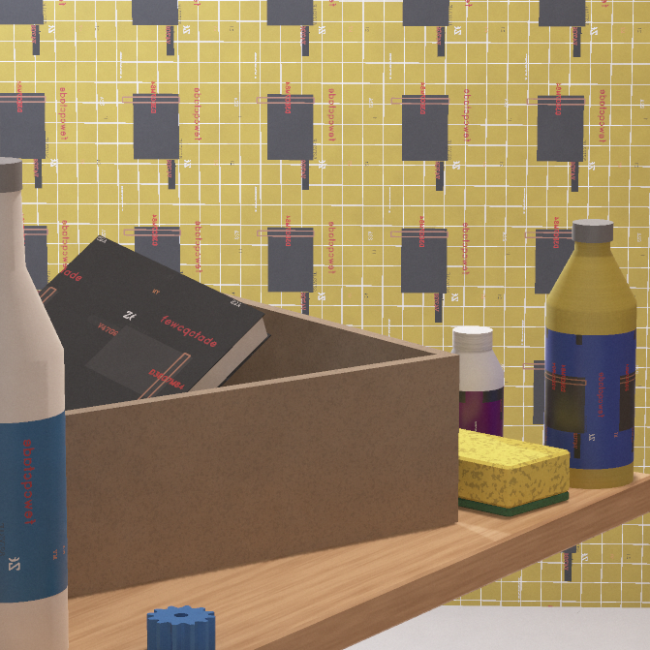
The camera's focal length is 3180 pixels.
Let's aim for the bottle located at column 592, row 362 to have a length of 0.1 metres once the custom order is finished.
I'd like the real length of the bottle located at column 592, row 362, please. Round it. 0.2 metres
